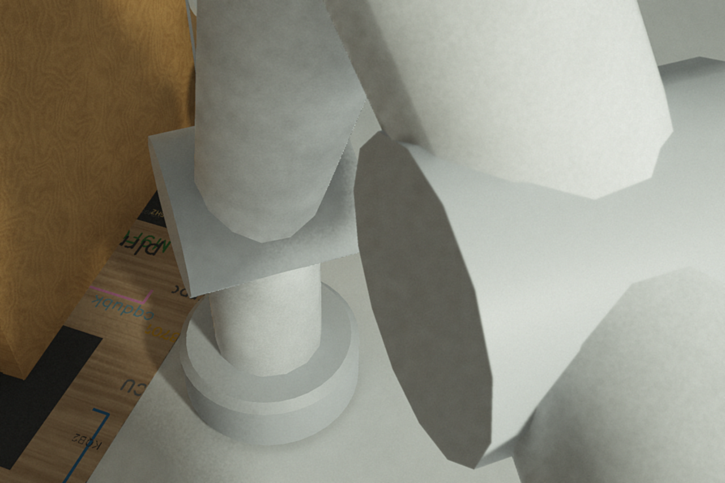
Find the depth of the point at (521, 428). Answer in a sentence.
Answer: The point at (521, 428) has a depth from the camera of 15.4 centimetres.
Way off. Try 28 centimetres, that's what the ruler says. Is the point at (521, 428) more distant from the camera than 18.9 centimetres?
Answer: Yes.
